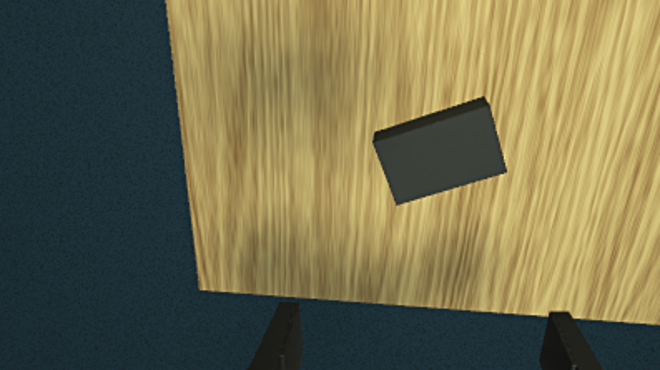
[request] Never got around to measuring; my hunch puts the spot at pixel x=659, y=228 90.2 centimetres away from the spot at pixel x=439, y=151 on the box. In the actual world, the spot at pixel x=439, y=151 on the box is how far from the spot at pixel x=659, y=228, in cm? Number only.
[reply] 19.8
